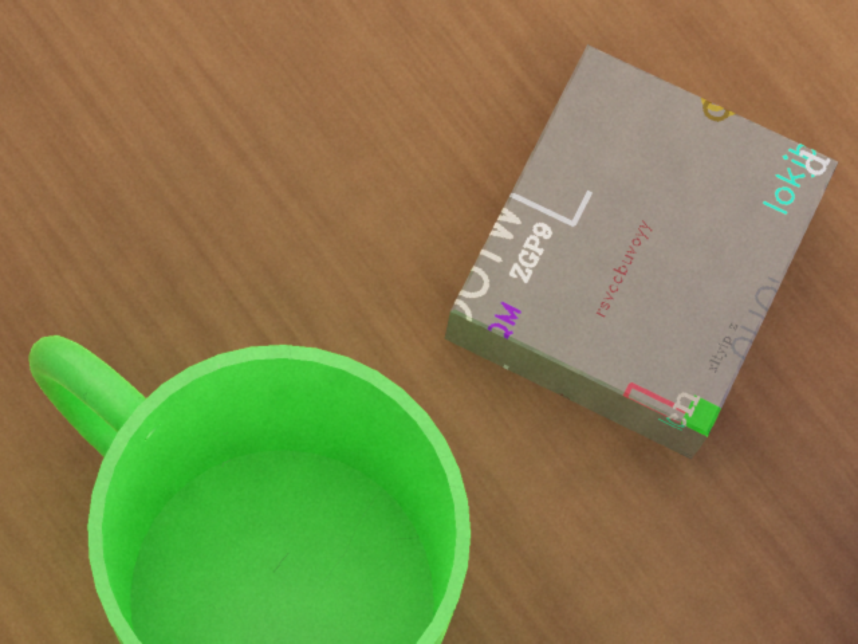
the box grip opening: 7 cm
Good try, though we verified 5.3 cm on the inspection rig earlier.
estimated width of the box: 5.3 cm
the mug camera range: 46.2 cm
